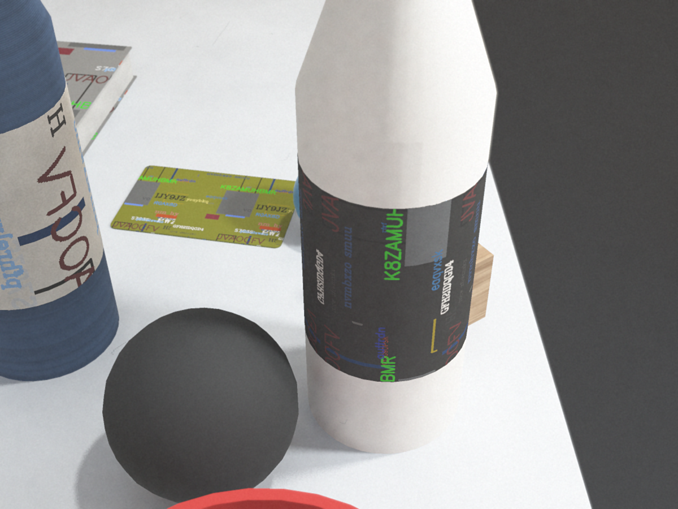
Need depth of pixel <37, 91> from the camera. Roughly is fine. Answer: about 0.3 metres
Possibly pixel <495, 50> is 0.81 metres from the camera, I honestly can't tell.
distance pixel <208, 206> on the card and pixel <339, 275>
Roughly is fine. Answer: about 0.18 metres
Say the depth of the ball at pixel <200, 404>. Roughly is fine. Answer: about 0.28 metres
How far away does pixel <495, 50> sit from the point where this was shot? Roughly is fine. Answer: about 2.14 metres
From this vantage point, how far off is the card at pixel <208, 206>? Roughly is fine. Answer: about 0.45 metres
